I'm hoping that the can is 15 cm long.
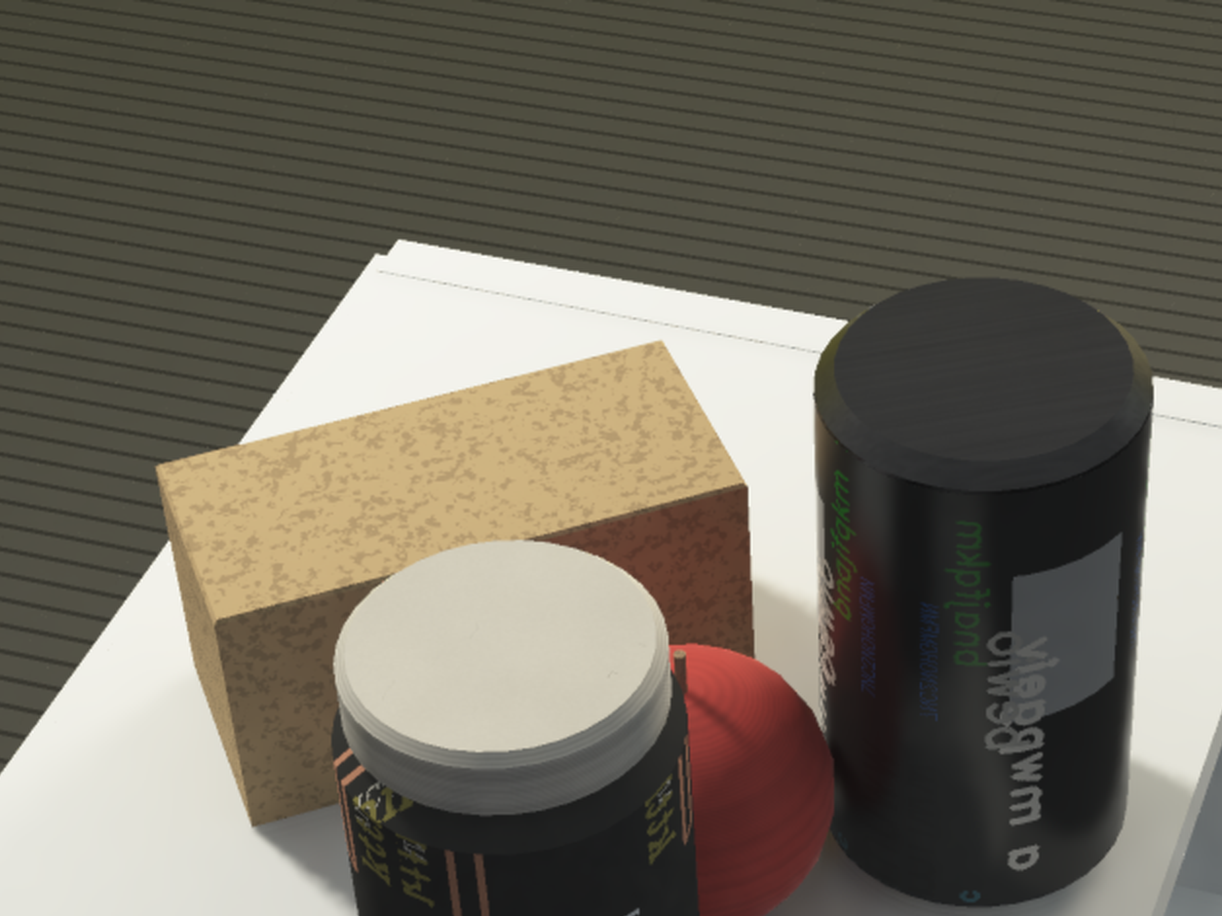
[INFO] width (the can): 6 cm
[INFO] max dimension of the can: 13 cm
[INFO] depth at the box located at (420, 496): 71 cm
